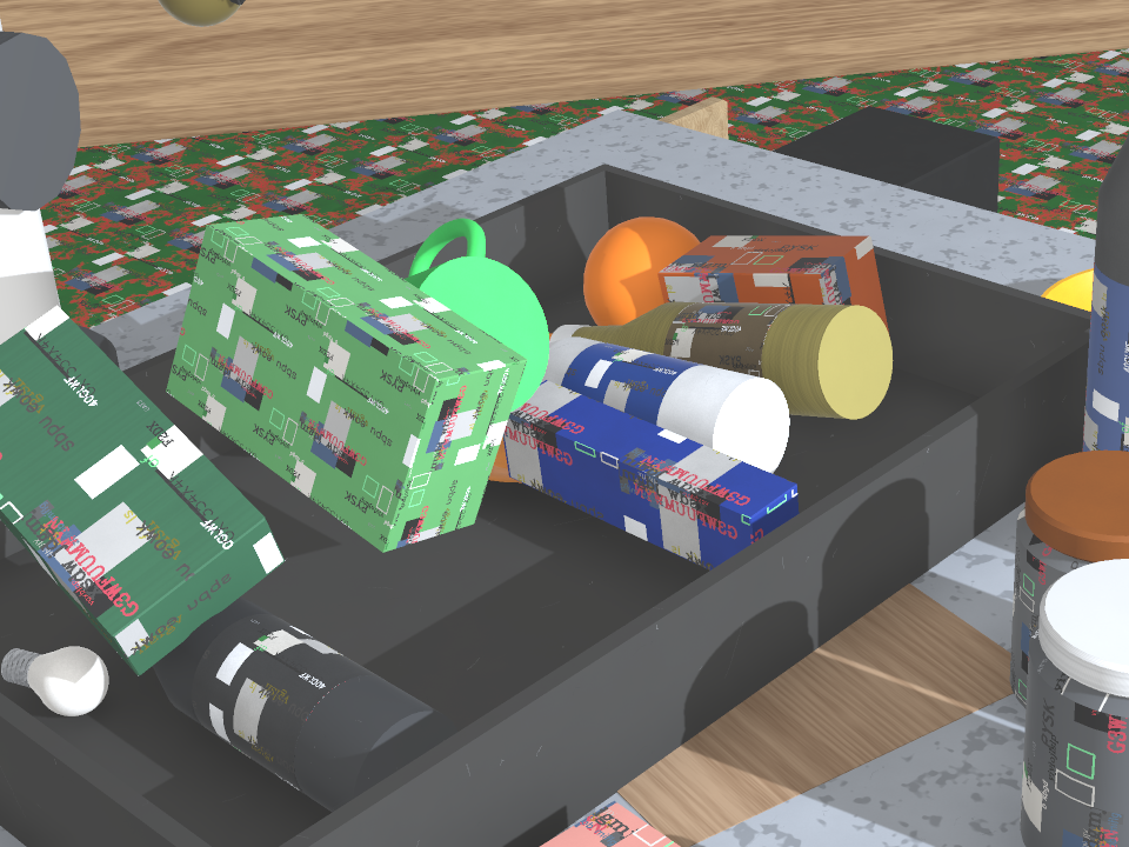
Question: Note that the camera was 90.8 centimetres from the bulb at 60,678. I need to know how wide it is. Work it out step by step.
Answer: Depth = 90.8 cm, as given
Edges: (54, 651), (56, 712)
Apparent size = sqrt((56 - 54)^2 + (712 - 651)^2) = 61 px
Focal length ≈ 2000 px
True size = depth * apparent size / focal length = 90.8 * 61 / 2000 = 2.8 cm
